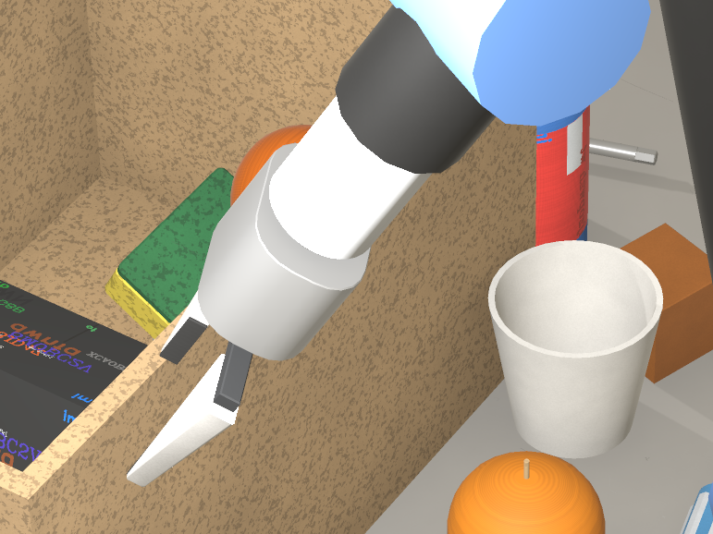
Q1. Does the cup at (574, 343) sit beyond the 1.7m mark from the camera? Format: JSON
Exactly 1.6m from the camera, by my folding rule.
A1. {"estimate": false}

